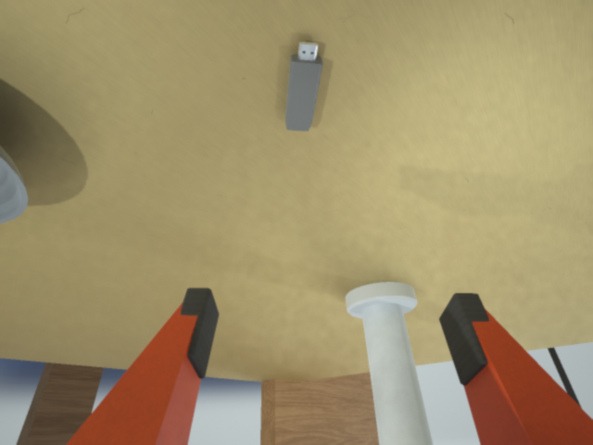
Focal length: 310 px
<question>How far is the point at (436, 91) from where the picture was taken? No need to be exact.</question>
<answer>16 centimeters</answer>
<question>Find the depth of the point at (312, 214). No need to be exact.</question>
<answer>25 centimeters</answer>
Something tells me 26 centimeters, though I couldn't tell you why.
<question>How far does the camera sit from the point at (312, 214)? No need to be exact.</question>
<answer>25 centimeters</answer>
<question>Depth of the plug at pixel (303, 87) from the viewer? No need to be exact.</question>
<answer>15 centimeters</answer>
